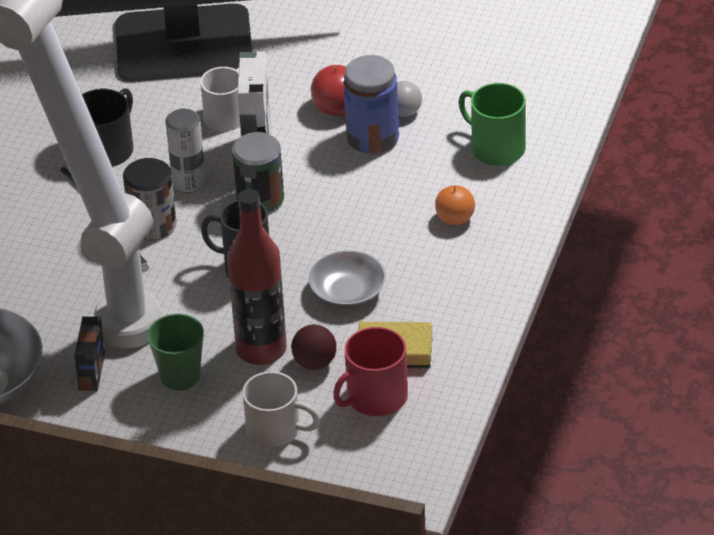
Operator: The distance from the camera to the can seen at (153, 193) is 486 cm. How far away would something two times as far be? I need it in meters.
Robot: Going by the figure you gave, it's 9.72m.
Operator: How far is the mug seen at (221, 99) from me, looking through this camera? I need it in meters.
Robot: The camera is 5.06m from the mug seen at (221, 99).
